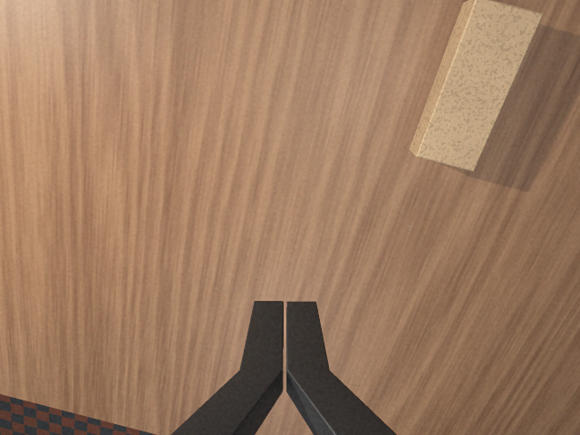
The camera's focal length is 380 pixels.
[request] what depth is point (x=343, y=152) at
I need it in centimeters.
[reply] 23.2 cm
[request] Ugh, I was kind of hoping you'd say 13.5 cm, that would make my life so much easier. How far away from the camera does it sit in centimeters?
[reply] 23.2 cm
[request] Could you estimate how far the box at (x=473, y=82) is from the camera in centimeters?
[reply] 19.1 cm
